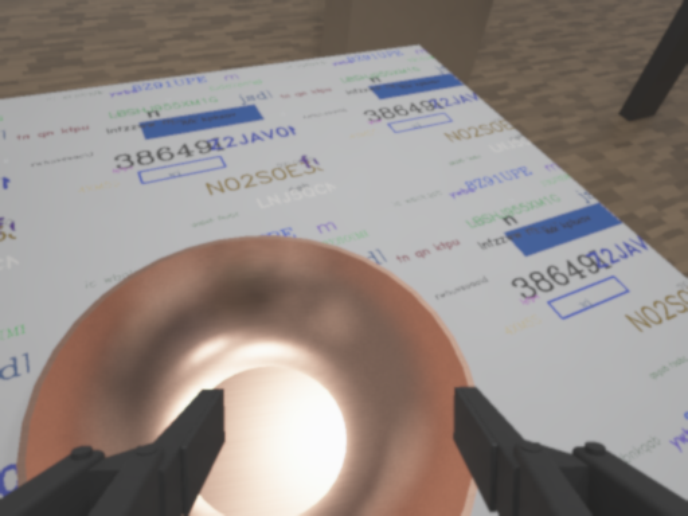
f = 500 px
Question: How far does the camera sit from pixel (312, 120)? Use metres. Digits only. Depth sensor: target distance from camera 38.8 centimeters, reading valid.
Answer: 0.388

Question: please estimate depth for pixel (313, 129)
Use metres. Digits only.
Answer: 0.38

